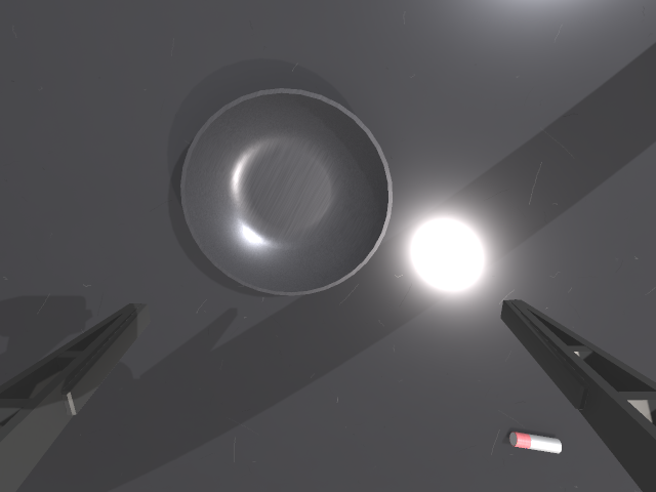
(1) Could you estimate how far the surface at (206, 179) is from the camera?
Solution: 308 mm
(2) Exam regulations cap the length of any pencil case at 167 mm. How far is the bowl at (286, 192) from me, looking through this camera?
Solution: 329 mm
